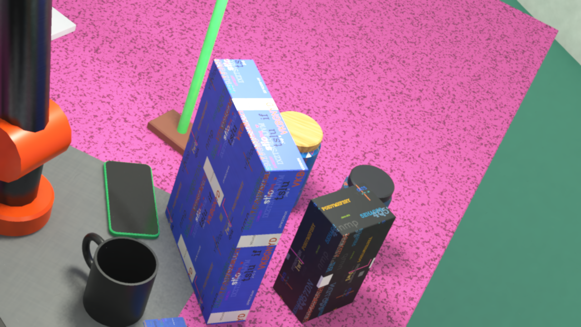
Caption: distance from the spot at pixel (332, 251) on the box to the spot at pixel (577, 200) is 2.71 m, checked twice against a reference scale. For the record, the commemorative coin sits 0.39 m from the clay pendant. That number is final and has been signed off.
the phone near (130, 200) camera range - 2.06 m
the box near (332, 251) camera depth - 1.86 m
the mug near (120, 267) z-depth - 1.9 m
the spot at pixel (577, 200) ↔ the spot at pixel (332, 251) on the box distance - 2.71 m
